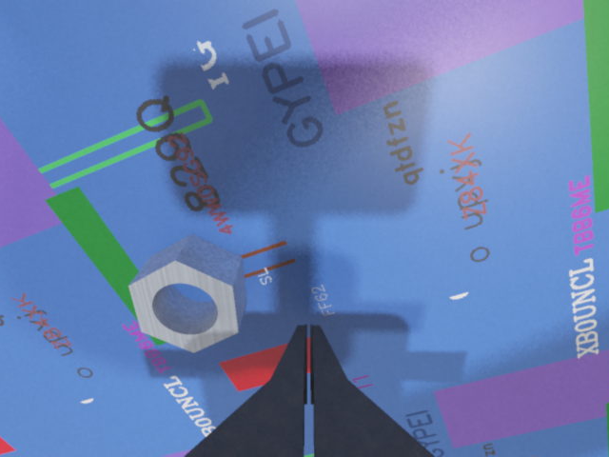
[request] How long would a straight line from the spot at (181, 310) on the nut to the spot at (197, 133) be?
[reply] 62 mm.
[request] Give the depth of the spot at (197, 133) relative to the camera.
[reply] 112 mm.
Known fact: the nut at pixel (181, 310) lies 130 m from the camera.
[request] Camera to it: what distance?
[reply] I think there's been a mix-up: it looks like 134 mm, not 130 m.
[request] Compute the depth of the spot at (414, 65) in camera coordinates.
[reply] 102 mm.
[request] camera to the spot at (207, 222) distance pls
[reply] 126 mm.
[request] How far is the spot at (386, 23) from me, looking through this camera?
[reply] 98 mm.
